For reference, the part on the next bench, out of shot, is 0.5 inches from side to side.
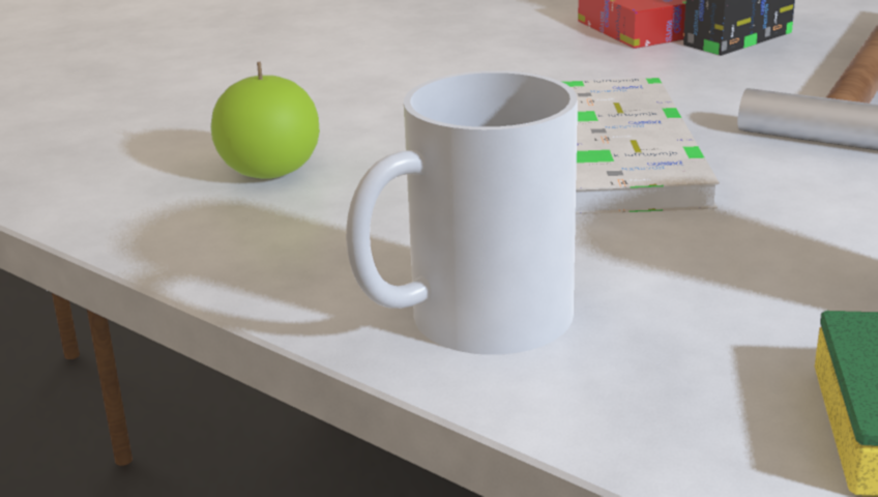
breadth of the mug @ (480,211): 3.9 inches
